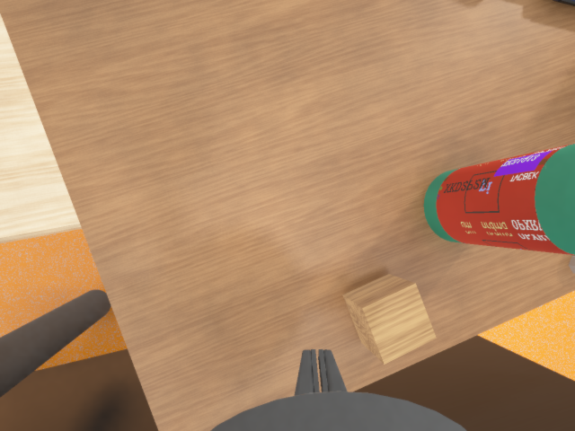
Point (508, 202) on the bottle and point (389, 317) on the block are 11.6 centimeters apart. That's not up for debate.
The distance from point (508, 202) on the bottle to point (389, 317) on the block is 11.6 centimeters.
